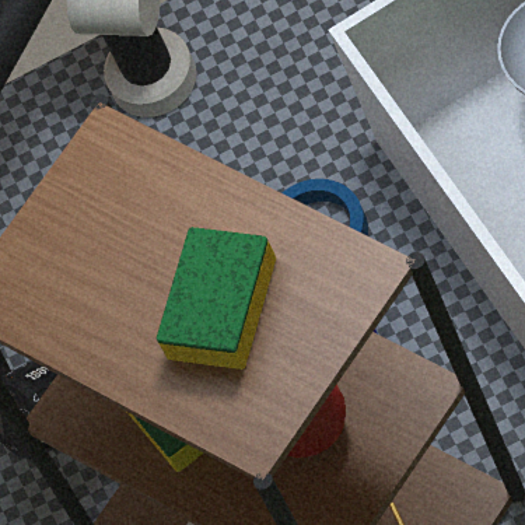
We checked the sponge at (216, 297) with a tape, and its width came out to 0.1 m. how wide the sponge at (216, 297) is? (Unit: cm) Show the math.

Real size = 10.0 cm (given)
Answer: 10.0 cm
